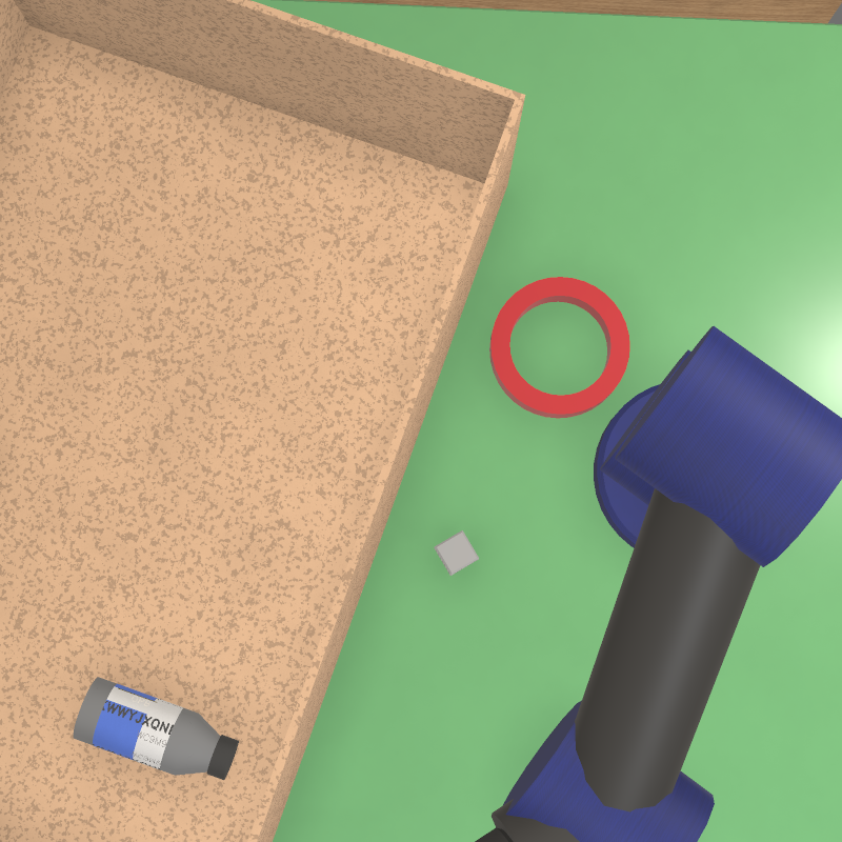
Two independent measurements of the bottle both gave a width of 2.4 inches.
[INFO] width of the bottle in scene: 2.4 inches
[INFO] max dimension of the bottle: 5.9 inches
